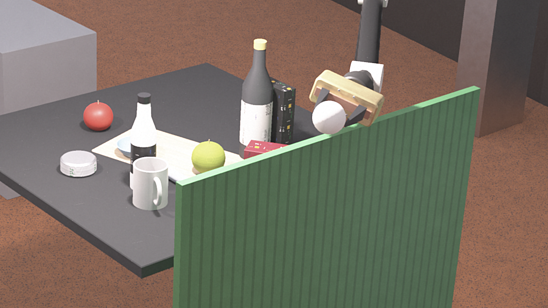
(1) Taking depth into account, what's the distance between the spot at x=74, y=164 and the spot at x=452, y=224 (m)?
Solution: 0.92
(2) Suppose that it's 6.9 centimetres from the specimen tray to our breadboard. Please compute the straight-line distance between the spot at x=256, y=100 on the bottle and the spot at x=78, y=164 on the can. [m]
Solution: 0.45
